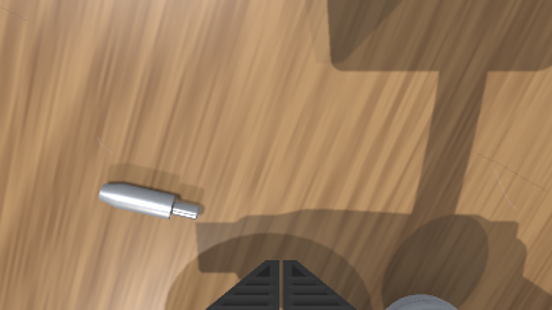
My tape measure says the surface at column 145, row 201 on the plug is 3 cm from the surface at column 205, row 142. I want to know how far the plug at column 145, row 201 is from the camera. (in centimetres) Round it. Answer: Depth: 18 cm.
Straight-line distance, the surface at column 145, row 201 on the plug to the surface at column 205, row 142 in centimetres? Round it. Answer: It comes to 3 cm.
